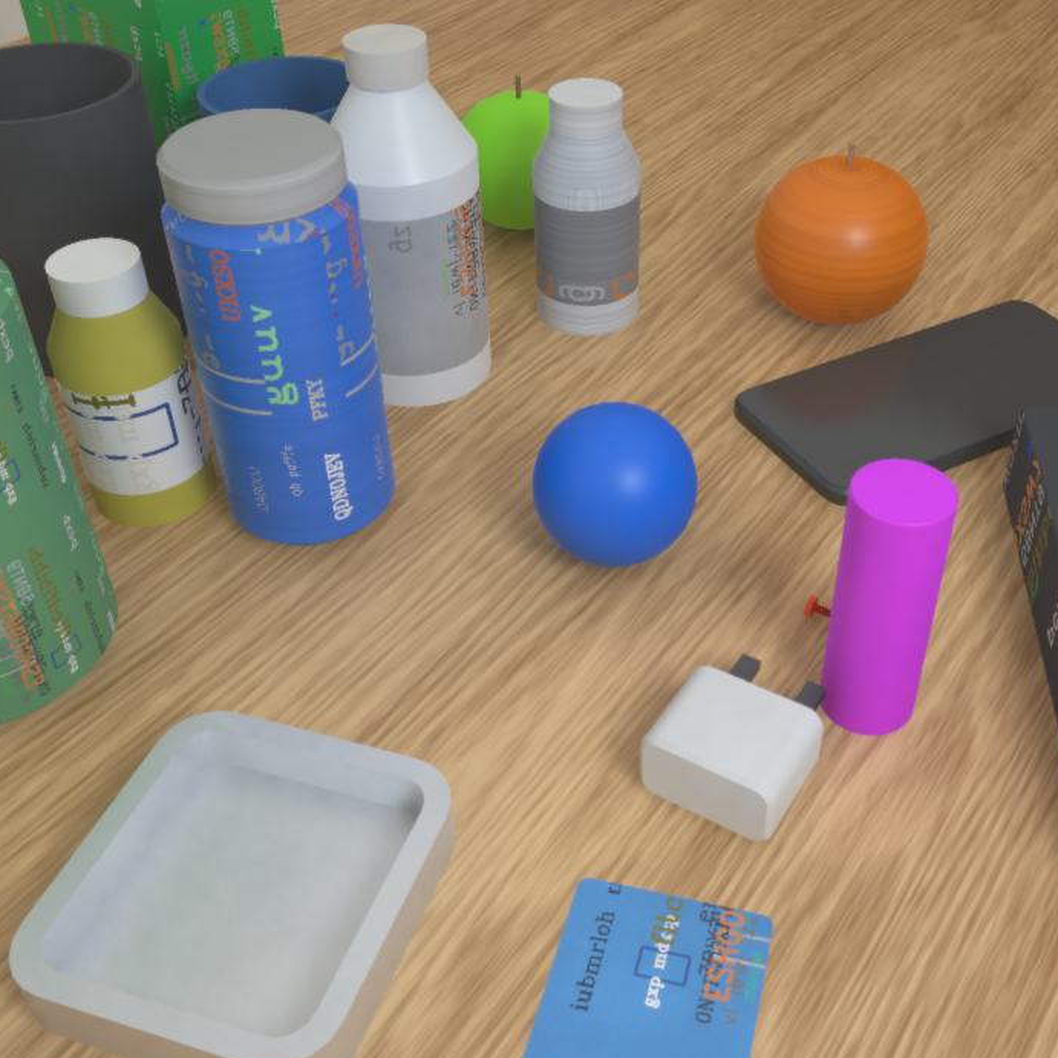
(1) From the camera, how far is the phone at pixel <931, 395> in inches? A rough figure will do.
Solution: about 21 in
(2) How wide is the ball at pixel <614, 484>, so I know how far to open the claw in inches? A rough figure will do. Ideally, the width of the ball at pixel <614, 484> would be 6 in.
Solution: about 2 in
